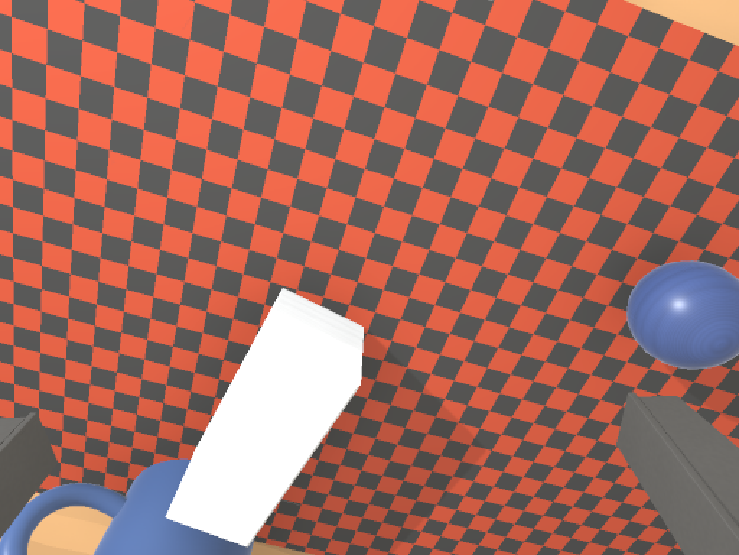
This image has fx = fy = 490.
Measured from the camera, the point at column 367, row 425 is 23.3cm away.
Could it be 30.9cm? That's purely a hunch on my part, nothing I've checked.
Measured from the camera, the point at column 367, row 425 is 23.3cm away.
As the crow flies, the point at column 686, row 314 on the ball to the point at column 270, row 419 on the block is 14.9cm.
